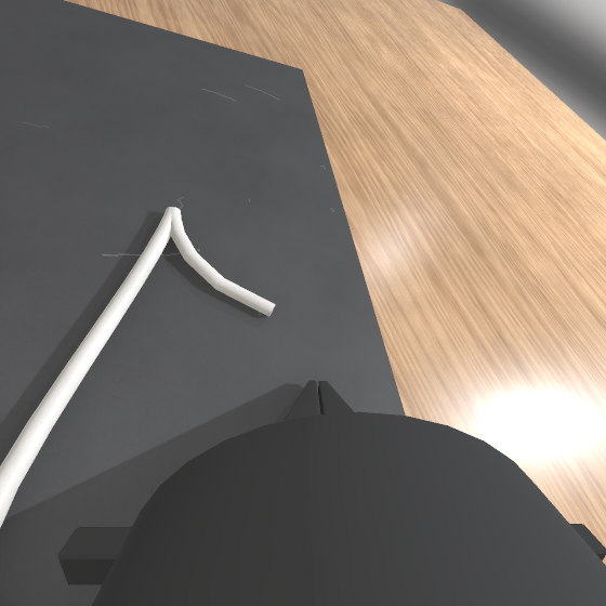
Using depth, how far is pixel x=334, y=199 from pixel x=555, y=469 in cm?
18.8 centimetres
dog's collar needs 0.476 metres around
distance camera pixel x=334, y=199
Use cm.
18.4 centimetres
